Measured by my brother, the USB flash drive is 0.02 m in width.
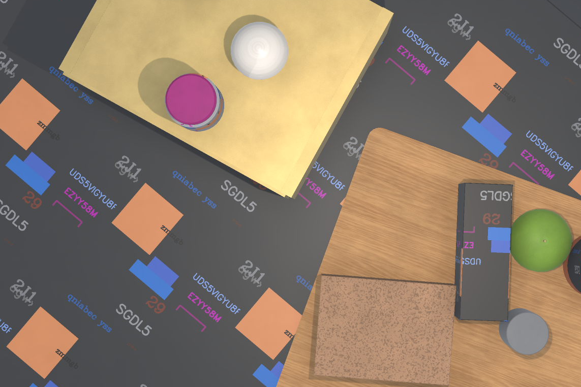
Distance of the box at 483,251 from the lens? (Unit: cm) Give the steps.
Real span ≈ 7.2 cm
Edges: (456, 251), (510, 253)
Span in the image = √((510 − 456)² + (253 − 251)²) = 54 px
Focal length ≈ 1590 px
Distance from the camera = focal length × real span ÷ span in the image = 1590 × 7.2 ÷ 54 = 212.0 cm
